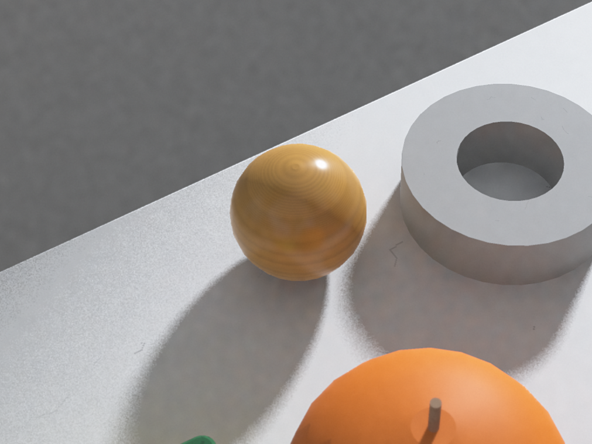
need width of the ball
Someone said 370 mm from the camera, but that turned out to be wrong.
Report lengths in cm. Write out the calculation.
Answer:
Depth ≈ 35.1 cm
Opposite edges: (229, 212), (366, 212)
Apparent span = 366 - 229 = 137 px
Focal length ≈ 1240 px
True span = depth * apparent span / focal length = 35.1 * 137 / 1240 = 3.9 cm
